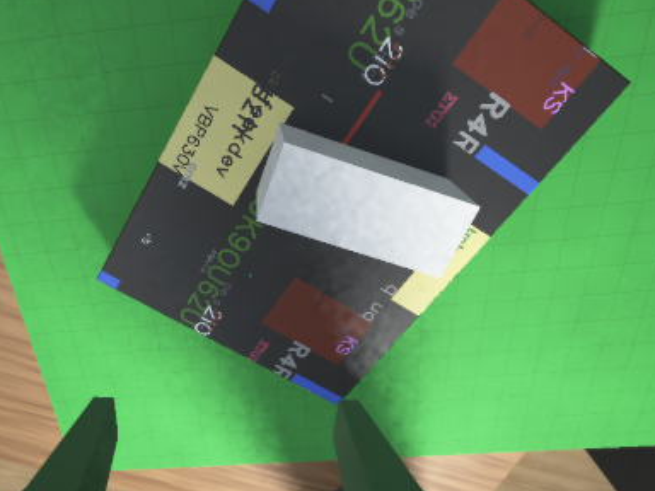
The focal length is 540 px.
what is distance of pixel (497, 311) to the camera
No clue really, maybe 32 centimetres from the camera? About 33.2 centimetres
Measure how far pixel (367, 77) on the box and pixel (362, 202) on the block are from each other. About 5.6 centimetres
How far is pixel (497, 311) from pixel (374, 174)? About 15.7 centimetres
